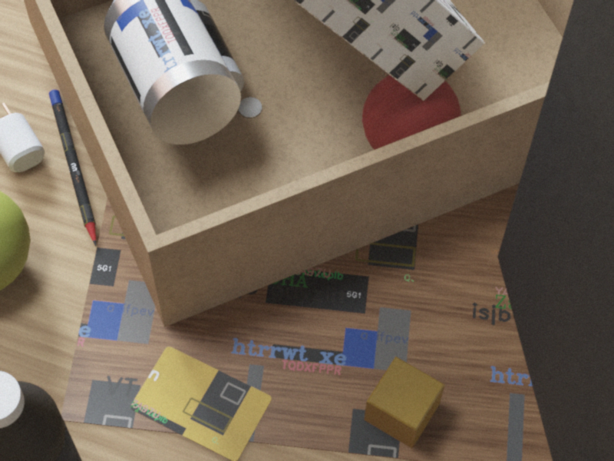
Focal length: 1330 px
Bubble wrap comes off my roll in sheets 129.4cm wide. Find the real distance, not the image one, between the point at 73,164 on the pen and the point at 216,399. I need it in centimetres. In the real scene, the point at 73,164 on the pen and the point at 216,399 are separated by 22 cm, point to point.
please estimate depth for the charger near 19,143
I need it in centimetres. The range from the camera to the charger near 19,143 is 100.8 cm.
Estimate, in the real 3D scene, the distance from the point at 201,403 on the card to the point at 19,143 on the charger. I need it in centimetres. Straight-line distance, the point at 201,403 on the card to the point at 19,143 on the charger: 24.8 cm.
